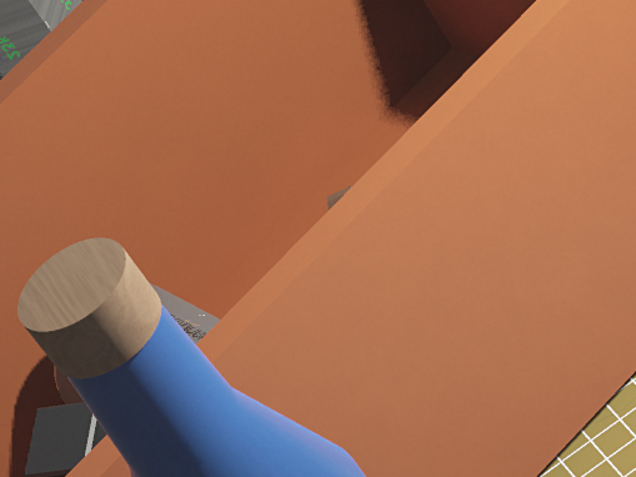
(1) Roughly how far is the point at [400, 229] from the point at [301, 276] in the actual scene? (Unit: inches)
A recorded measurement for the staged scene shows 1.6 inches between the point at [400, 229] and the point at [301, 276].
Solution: 1.6 inches
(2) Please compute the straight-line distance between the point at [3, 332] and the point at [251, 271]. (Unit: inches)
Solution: 4.4 inches
